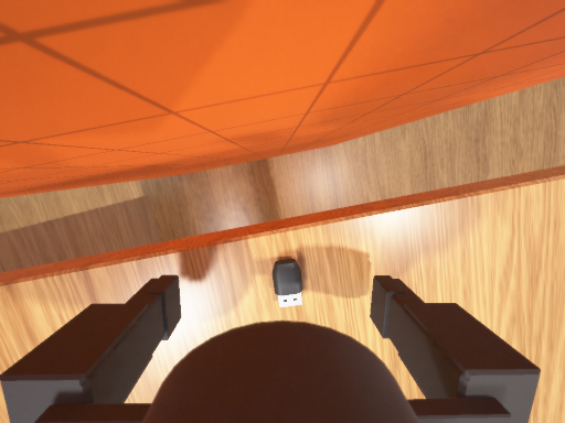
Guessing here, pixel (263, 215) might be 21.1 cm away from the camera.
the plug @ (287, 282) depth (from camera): 14.8 cm
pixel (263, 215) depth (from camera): 95.8 cm
